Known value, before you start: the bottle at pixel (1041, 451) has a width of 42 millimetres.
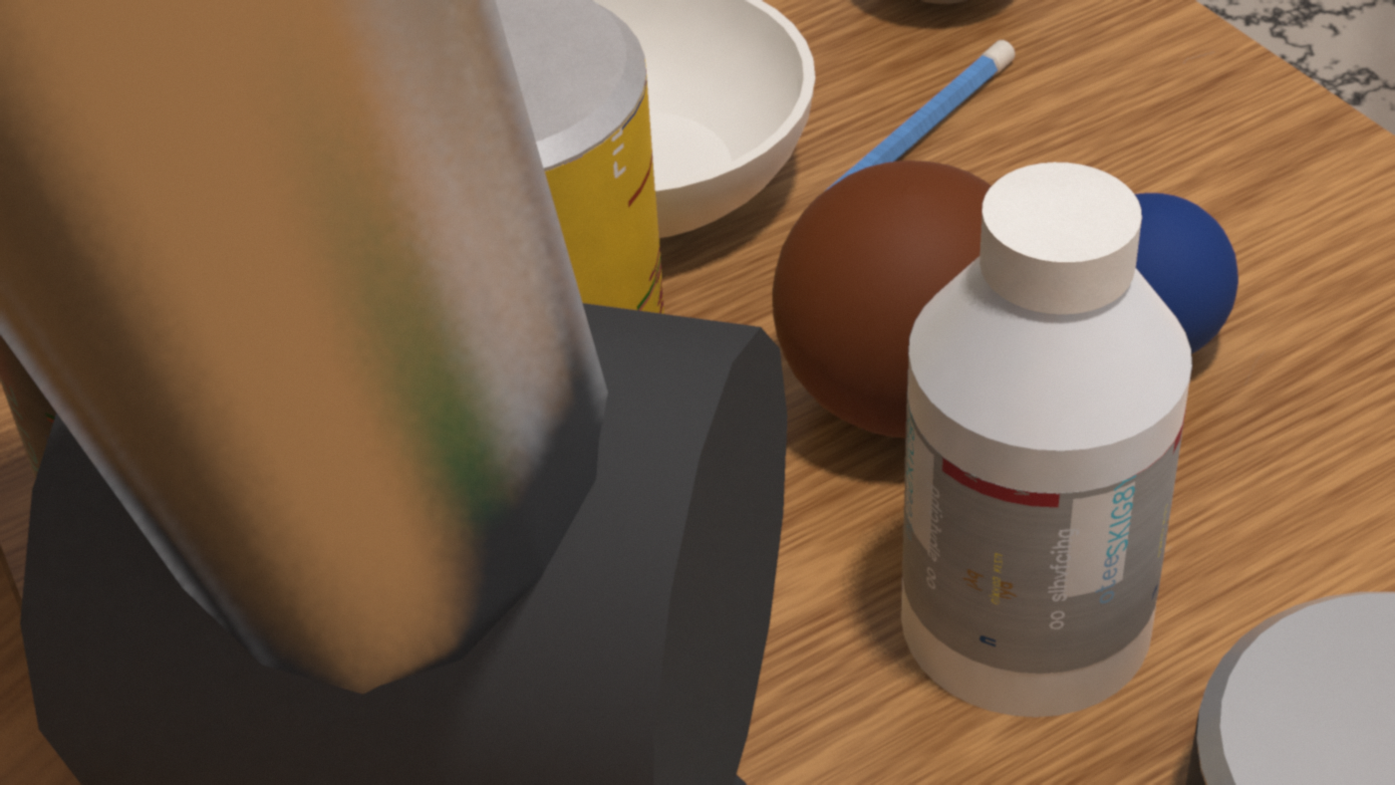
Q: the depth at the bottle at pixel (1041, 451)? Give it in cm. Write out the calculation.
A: True size = 4.2 cm (as stated)
Edge pixels: (906, 433), (1179, 445)
Apparent size = sqrt((1179 - 906)^2 + (445 - 433)^2) = 273 px
Focal length: about 2240 px
Distance from the camera = focal length * true size / apparent size = 2240 * 4.2 / 273 = 34.5 cm
